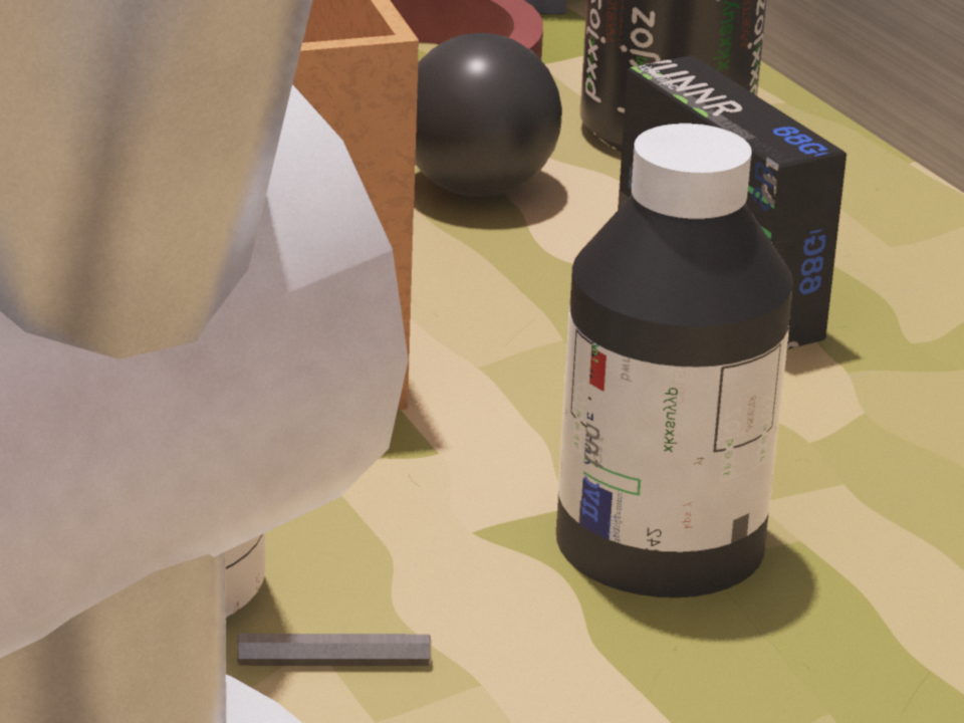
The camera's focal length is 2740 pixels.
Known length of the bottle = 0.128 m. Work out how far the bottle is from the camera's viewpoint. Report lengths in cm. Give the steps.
True span ≈ 12.8 cm (your figure)
Opposite edges: (659, 597), (693, 124)
Span in the image = sqrt((693 - 659)^2 + (597 - 124)^2) = 474 px
Depth = focal length * true span / span in the image = 2740 * 12.8 / 474 = 74.0 cm
